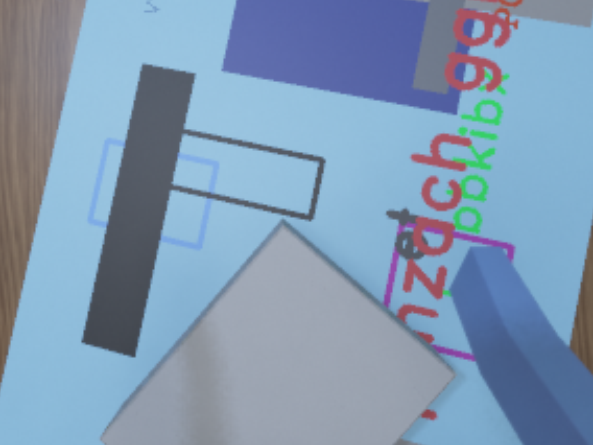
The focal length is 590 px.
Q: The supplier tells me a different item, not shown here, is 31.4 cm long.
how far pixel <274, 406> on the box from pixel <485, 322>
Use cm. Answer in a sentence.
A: Taking depth into account, pixel <274, 406> on the box and pixel <485, 322> are 12 cm apart.
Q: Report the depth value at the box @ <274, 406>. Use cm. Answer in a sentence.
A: Measured from the camera, the box @ <274, 406> is 20.7 cm away.
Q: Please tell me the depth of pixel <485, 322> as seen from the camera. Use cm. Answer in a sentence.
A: The scene depth at pixel <485, 322> is 10.2 cm.
